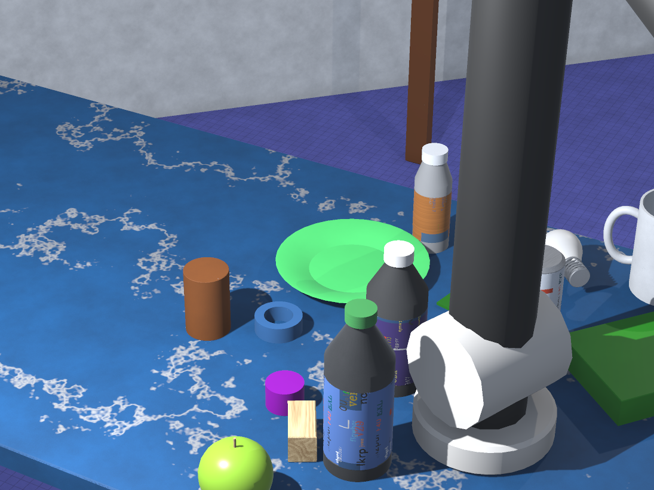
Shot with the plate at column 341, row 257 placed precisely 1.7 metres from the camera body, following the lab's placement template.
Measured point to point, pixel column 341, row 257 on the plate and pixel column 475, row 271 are 0.4 metres apart.
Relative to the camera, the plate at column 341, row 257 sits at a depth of 1.7 metres.
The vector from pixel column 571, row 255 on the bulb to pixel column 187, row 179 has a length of 0.5 metres.
